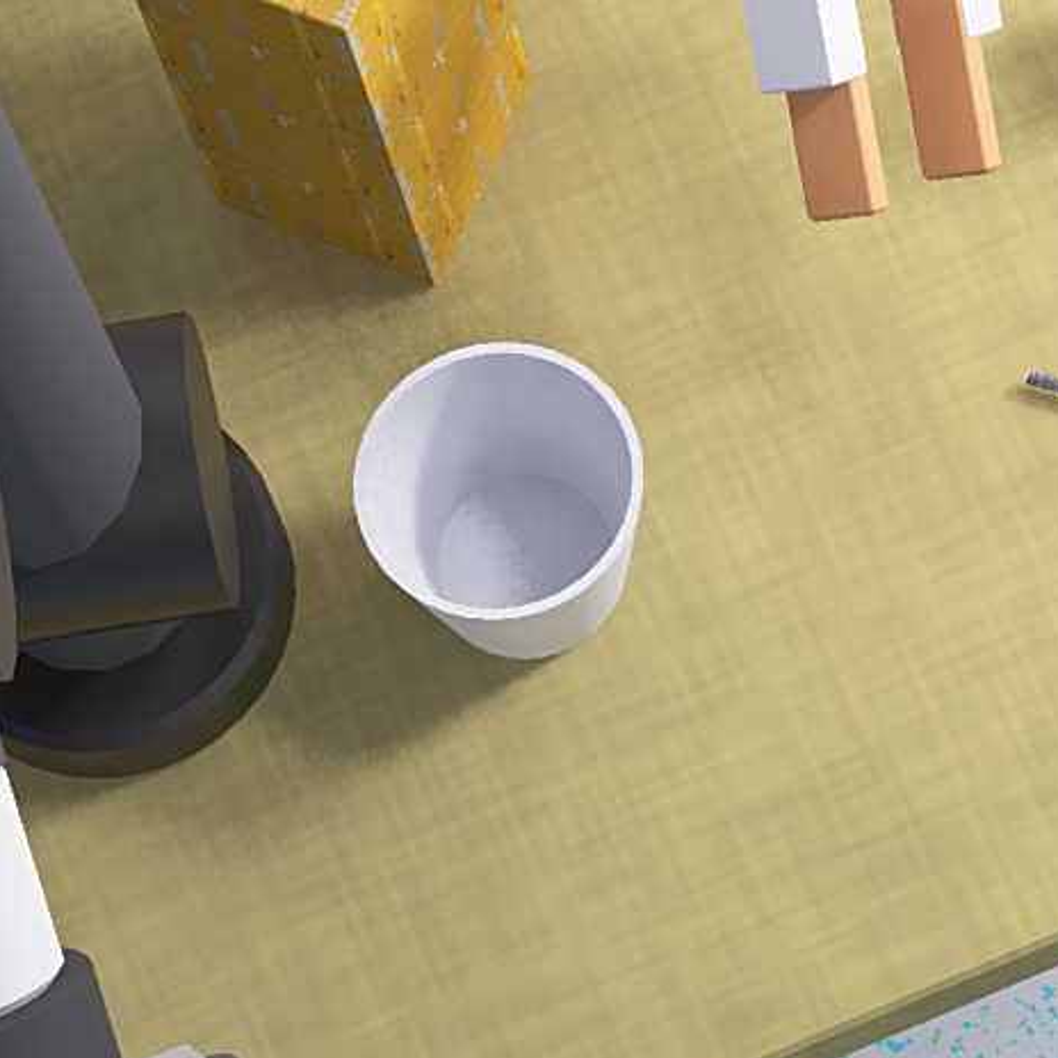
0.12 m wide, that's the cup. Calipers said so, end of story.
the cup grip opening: 0.12 m
